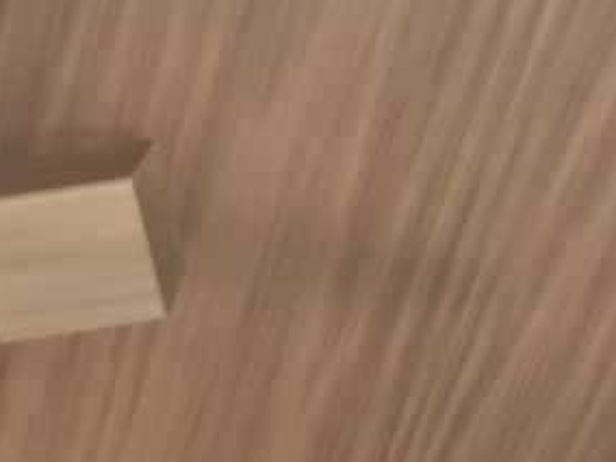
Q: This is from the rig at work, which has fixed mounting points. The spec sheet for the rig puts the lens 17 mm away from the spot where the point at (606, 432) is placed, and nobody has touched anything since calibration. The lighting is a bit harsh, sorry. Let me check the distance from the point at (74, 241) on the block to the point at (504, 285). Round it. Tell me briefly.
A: Straight line: 7 cm.
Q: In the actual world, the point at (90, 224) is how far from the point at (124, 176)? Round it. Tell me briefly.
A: I'd say 1 cm.
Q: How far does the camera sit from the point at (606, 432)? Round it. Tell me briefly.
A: It looks closer to 17 cm, so I'd double-check that 17 mm.
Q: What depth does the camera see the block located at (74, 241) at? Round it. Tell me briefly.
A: It's 14 cm away.
